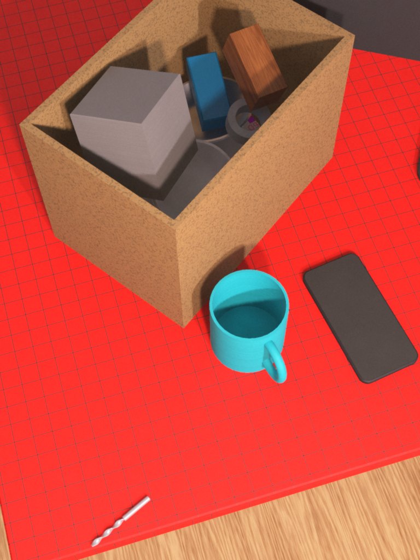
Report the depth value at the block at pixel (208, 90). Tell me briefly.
Close to 104.1 cm.

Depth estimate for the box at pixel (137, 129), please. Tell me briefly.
88.6 cm, roughly.

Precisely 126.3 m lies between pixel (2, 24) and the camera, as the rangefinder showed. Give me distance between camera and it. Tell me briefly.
That 126.3 m doesn't fit this picture. I'd estimate 126.3 cm.

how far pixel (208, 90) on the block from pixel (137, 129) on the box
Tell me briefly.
Approximately 18.4 cm.

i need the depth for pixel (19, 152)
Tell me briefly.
Its depth is about 116.3 cm.

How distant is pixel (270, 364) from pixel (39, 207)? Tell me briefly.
Around 35.4 cm, point to point.

